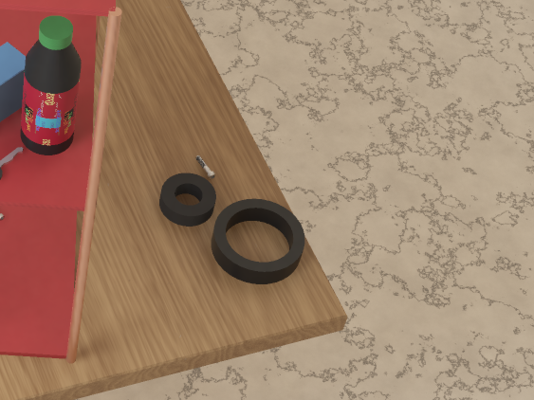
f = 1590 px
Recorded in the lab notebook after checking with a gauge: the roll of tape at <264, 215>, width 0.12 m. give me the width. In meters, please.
0.12 m
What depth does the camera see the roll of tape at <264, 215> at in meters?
2.16 m
